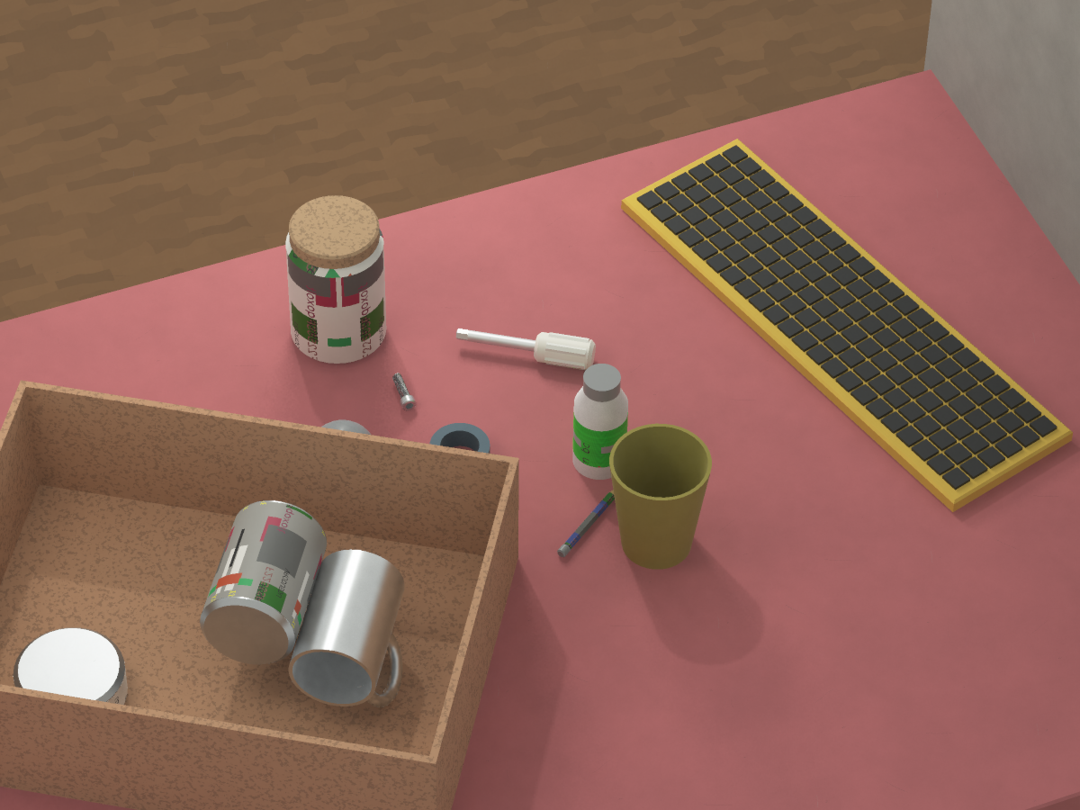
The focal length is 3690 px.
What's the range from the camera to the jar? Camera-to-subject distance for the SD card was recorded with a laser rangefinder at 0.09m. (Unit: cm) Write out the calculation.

Physical size ≈ 7.9 cm
Edge pixels: (288, 282), (384, 276)
Apparent size = √((384 - 288)² + (282 - 276)²) = 96 px
Distance from the camera = focal length · physical size / apparent size = 3690 · 7.9 / 96 = 303.7 cm
